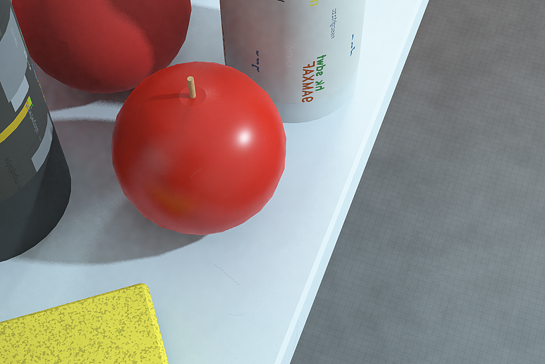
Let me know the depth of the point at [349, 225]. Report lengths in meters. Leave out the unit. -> 1.359
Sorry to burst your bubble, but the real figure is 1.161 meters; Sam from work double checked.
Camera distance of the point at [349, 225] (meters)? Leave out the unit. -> 1.161
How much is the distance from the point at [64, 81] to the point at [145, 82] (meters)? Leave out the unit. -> 0.056
